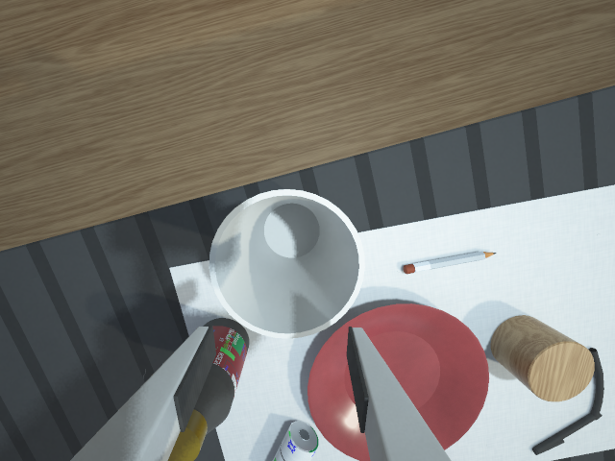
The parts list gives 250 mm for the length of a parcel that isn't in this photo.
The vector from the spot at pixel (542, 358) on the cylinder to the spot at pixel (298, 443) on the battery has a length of 233 mm.
